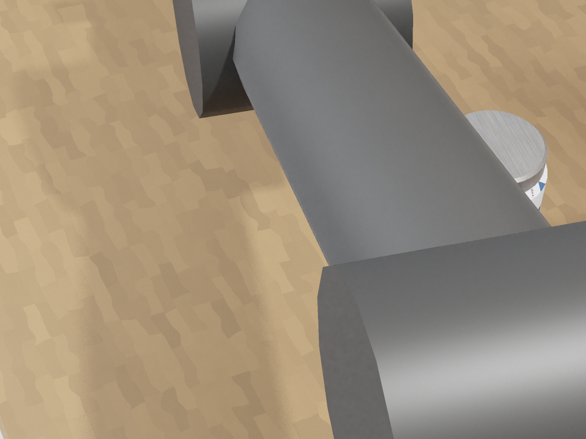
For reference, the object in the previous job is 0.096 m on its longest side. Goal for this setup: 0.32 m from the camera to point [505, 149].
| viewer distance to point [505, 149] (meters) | 0.753 |
